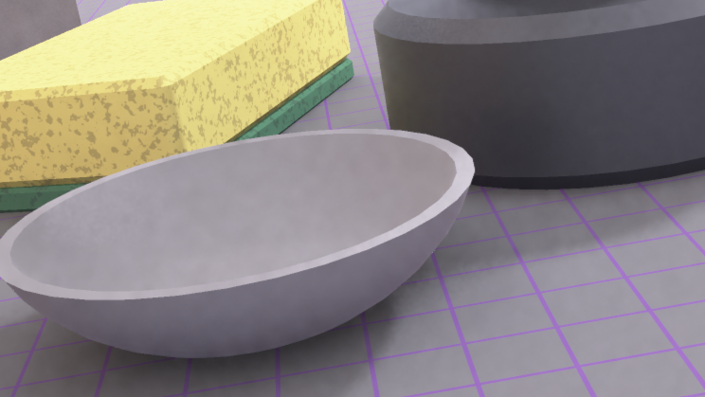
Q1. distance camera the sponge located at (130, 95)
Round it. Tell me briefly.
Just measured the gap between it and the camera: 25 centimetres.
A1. It's 25 centimetres away.

